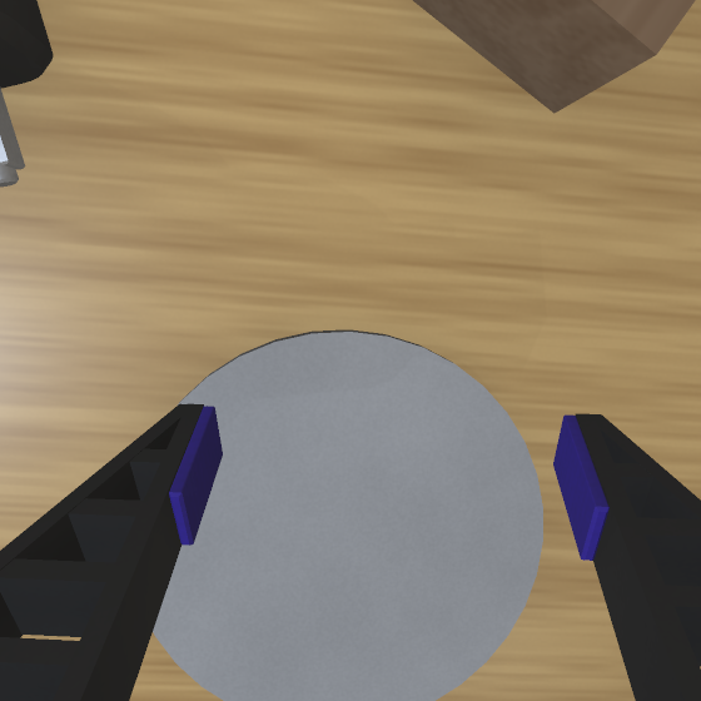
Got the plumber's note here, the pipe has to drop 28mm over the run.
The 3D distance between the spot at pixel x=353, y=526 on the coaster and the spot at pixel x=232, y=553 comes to 26mm.
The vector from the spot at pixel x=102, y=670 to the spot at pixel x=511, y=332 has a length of 95mm.
